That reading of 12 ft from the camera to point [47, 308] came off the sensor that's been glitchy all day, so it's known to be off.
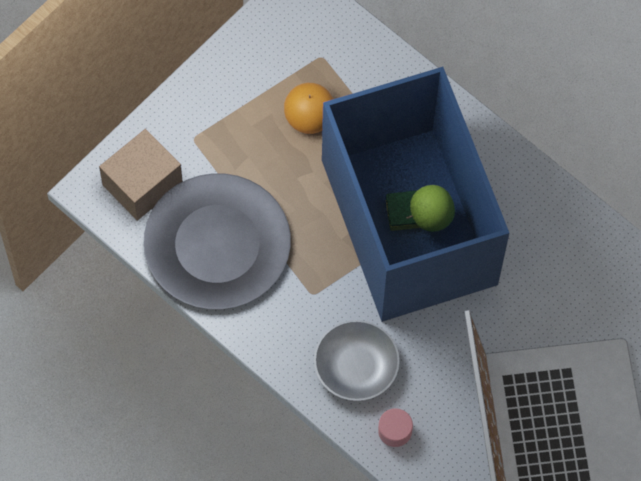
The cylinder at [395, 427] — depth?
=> Roughly 12.2 ft
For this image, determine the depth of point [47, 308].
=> Roughly 15 ft
